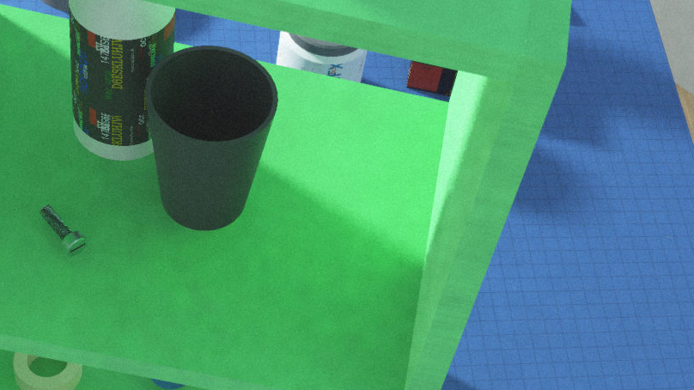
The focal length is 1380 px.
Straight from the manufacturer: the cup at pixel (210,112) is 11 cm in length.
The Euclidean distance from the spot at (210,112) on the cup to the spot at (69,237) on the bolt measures 11.2 cm.
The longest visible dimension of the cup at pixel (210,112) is 11 cm.
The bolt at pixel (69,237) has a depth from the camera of 80.5 cm.
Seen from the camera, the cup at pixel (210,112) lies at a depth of 83.7 cm.
